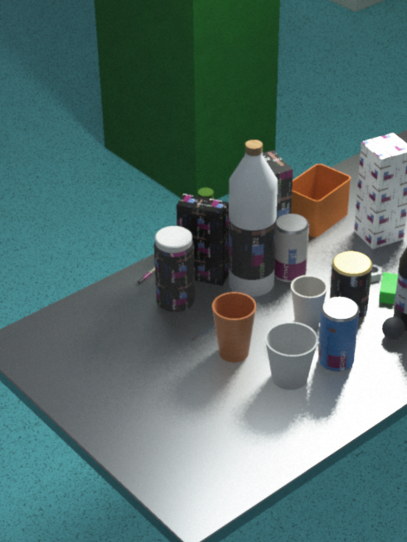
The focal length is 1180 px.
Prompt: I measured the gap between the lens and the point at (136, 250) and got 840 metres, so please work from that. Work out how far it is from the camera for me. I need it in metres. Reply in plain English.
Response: It looks closer to 3.63 metres, so I'd double-check that 840 metres.

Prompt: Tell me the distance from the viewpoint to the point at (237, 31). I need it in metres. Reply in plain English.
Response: 3.54 metres from the camera.

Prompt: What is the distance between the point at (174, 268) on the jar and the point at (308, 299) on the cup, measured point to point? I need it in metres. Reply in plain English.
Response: About 0.25 metres apart.

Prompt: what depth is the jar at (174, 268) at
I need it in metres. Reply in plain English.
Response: About 2.15 metres.

